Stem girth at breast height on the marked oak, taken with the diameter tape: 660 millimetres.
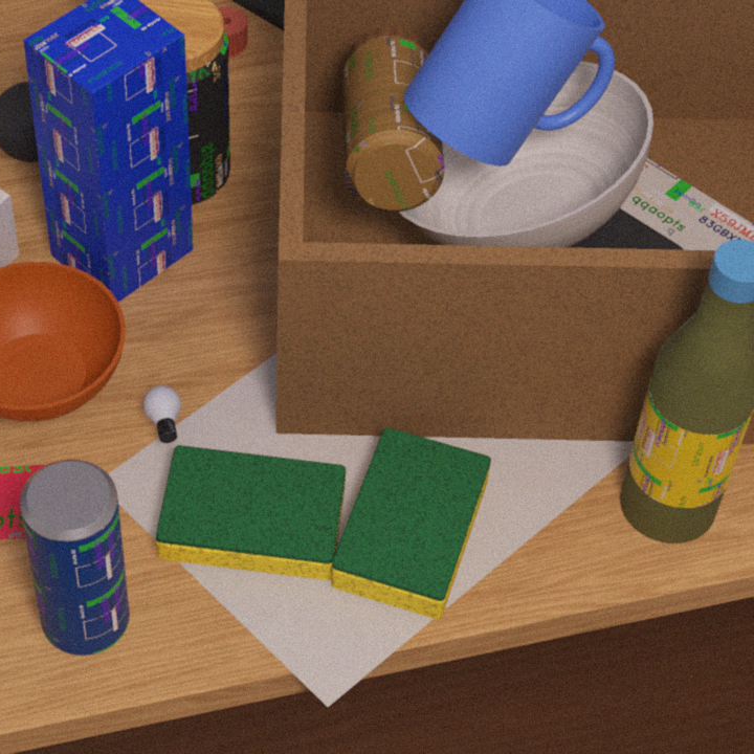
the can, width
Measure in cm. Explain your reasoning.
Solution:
Distance ≈ 106.3 cm
Edges: (30, 565), (122, 549)
Span in pixels = √((122 - 30)² + (565 - 549)²) = 93 px
Focal length ≈ 1920 px
Physical span = distance × span in pixels / focal length = 106.3 × 93 / 1920 = 5.1 cm
